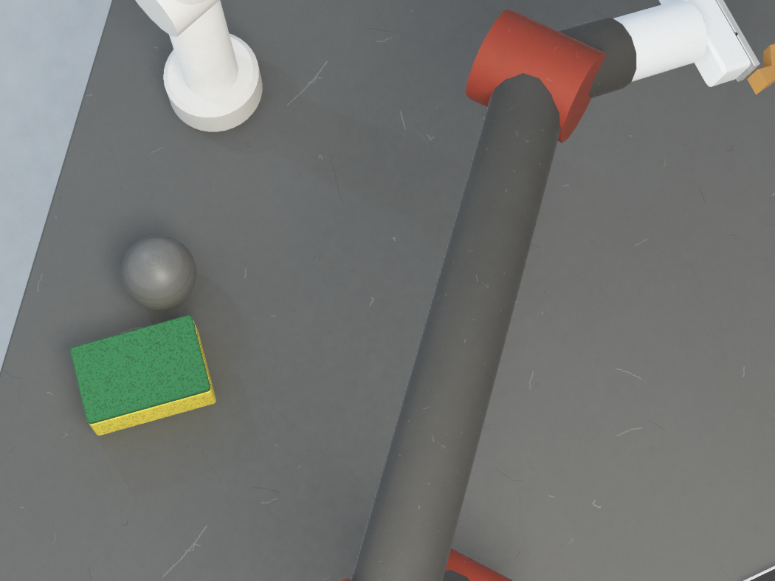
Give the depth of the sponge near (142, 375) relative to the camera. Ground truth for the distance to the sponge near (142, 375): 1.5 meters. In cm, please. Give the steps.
Distance ≈ 150.0 cm (from the question)
No estimate is needed, so the answer is 150.0 cm.
